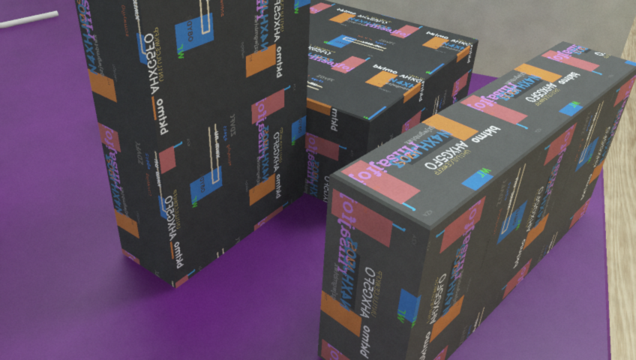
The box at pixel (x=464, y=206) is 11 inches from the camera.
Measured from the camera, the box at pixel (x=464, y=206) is 11 inches away.
